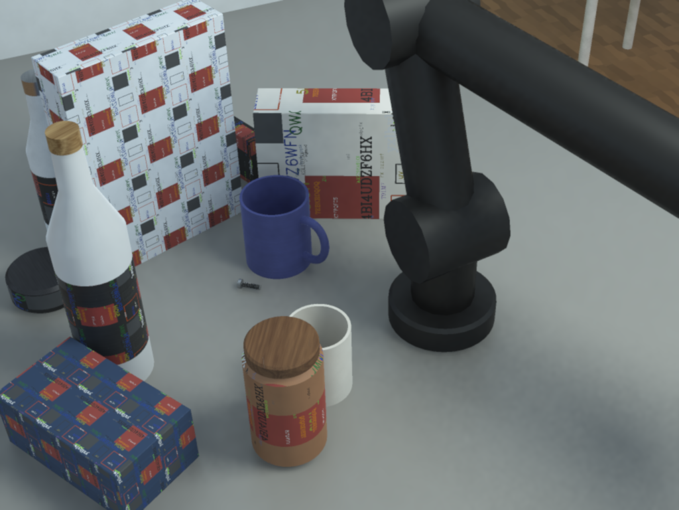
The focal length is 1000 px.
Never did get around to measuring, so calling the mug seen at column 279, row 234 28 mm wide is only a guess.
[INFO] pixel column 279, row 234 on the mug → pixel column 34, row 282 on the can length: 283 mm
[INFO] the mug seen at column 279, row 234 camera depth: 1140 mm
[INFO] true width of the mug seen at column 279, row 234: 90 mm
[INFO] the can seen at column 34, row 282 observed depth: 1136 mm
